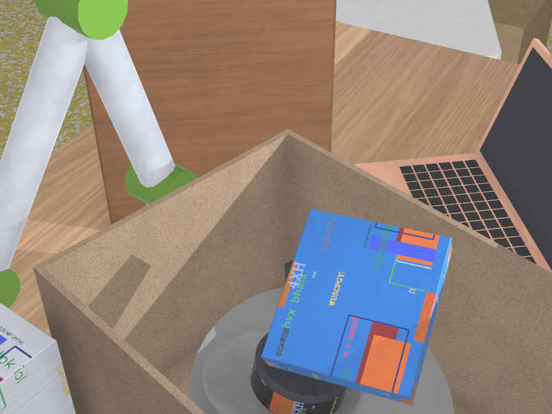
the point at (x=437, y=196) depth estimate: 1.088 metres
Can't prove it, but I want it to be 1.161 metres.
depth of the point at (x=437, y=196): 1.088 metres
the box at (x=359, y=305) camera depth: 0.657 metres
